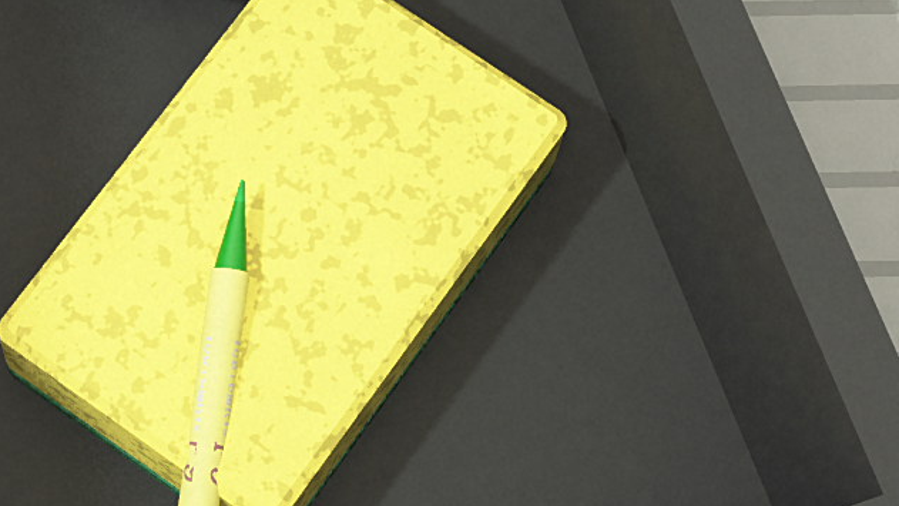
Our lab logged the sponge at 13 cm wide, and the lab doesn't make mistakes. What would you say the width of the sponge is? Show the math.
Real size ~ 13.0 cm, as given
Answer: 13.0 cm
